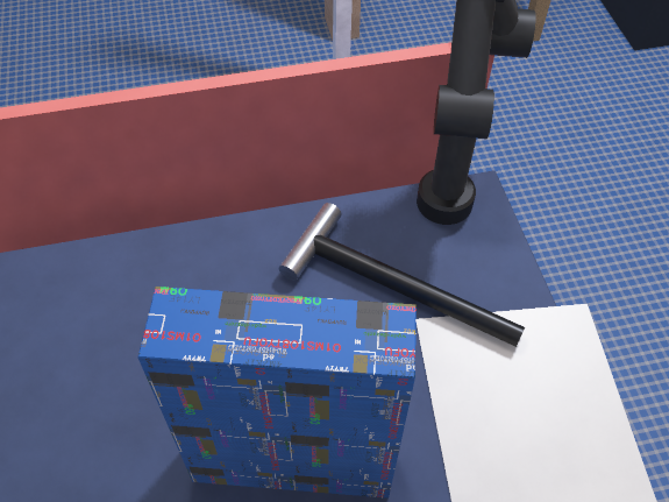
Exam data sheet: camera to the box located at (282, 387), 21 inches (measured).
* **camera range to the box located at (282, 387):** 21 inches.
